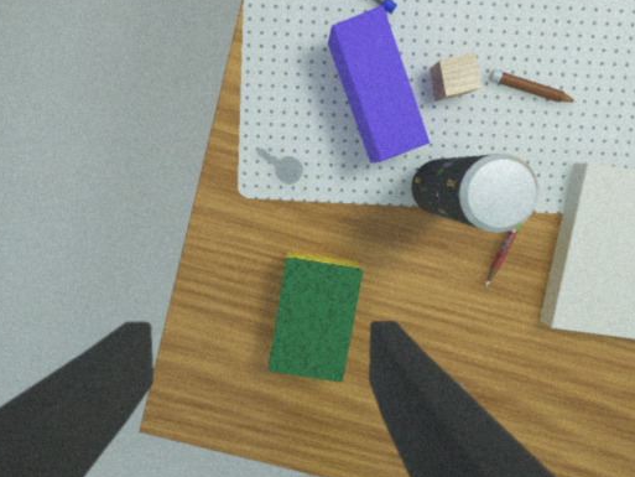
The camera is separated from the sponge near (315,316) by 0.403 metres.
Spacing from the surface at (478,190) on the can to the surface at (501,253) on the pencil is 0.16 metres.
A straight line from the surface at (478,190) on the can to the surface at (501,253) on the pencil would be 0.16 metres long.
